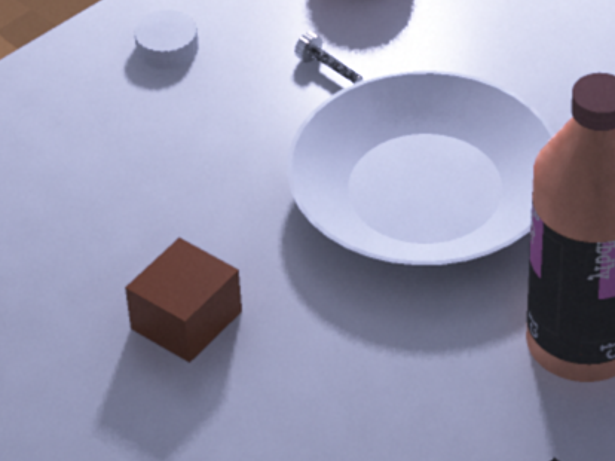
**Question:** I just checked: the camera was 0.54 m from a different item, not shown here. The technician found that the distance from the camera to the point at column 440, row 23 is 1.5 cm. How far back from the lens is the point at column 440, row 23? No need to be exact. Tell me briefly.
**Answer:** About 1.5 m, going by the photo. Is 1.5 cm a typo?

